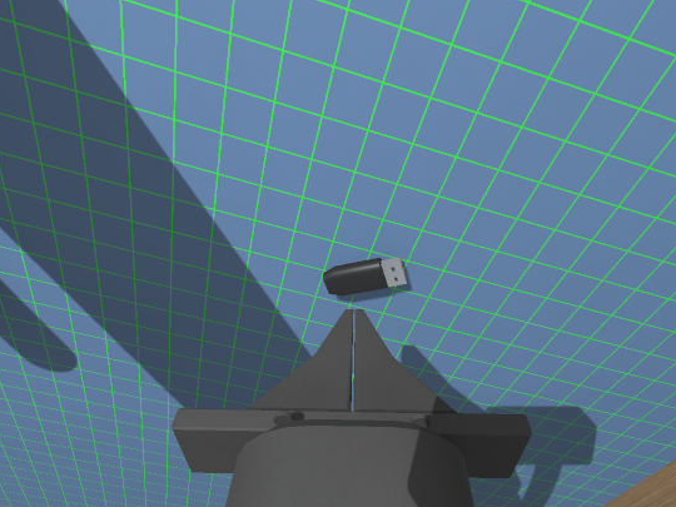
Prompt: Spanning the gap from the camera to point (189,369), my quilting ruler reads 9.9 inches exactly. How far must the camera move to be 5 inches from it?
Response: That comes to 4.9 inches.

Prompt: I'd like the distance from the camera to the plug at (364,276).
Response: 7.3 inches.

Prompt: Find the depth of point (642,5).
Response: The depth is 4.7 inches.

